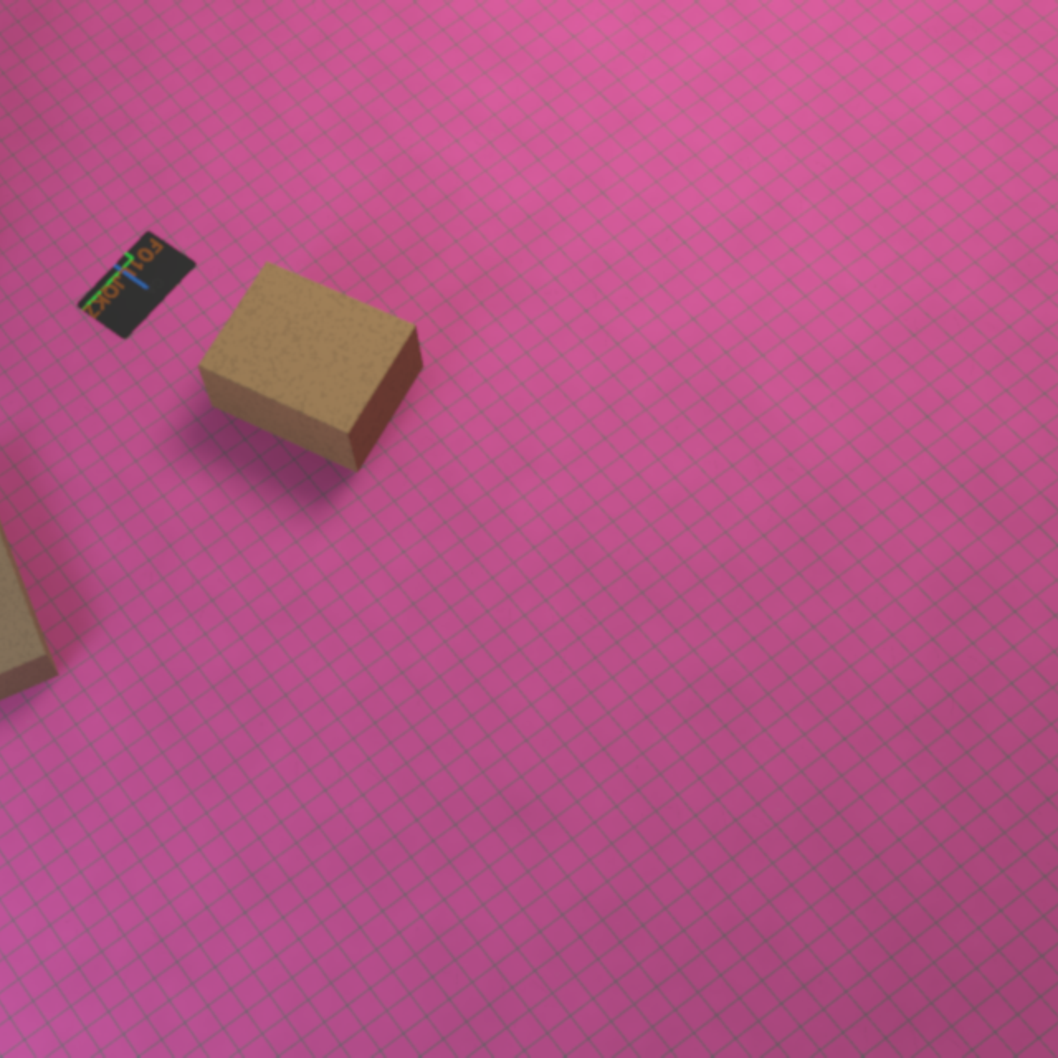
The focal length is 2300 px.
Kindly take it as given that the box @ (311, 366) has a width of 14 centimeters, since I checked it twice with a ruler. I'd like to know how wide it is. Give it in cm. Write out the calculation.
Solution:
Physical size: about 14.0 cm (from the question)
No estimate is needed, so the answer is 14.0 cm.
